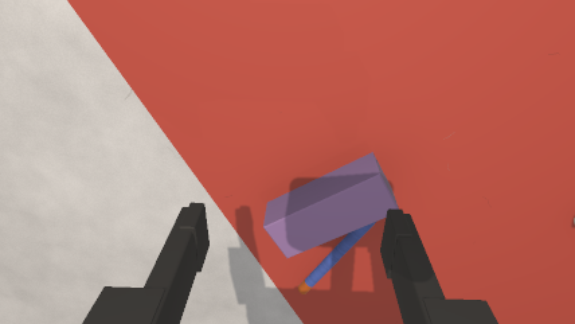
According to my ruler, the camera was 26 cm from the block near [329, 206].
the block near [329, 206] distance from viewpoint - 26 cm
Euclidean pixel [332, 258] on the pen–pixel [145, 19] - 22.5 cm
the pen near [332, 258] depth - 31.5 cm
